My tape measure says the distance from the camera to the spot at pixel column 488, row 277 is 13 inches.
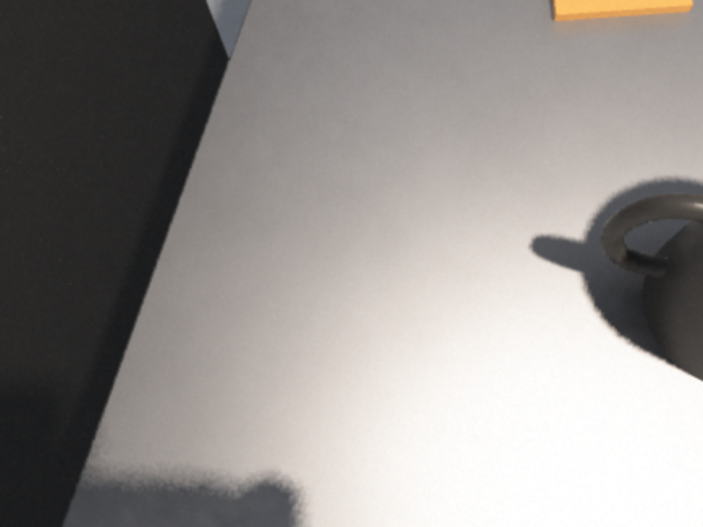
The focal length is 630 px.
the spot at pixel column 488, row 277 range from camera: 13 inches.
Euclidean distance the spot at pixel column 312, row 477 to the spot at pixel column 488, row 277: 5 inches.
